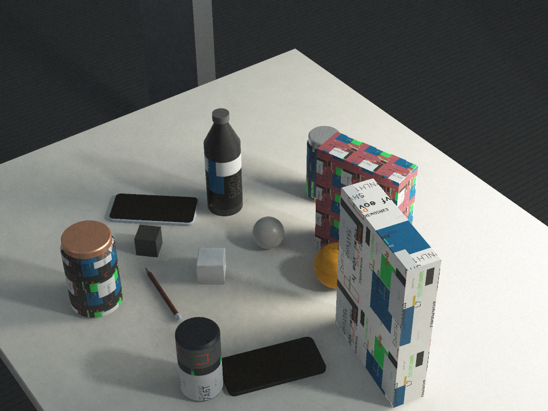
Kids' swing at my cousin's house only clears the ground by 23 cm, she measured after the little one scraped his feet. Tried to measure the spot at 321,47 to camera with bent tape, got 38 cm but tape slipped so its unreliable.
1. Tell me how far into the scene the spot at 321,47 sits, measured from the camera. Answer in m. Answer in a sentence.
Its depth is about 4.01 m.
